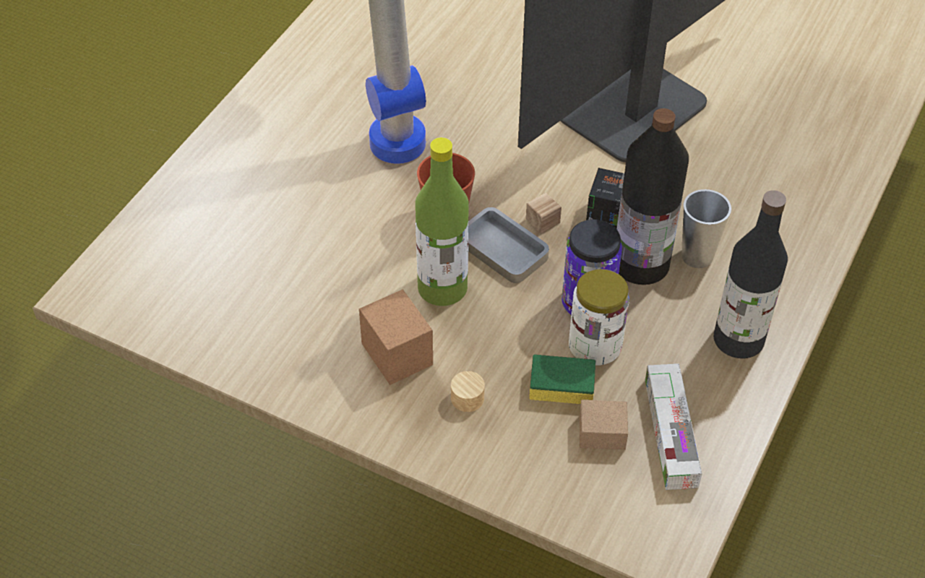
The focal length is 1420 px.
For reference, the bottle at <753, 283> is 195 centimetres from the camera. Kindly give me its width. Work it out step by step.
Depth = 195.0 cm, as given
Edges: (729, 267), (781, 281)
Apparent size = √((781 − 729)² + (281 − 267)²) = 54 px
True size = depth × apparent size ÷ focal length = 195.0 × 54 ÷ 1420 = 7.4 cm
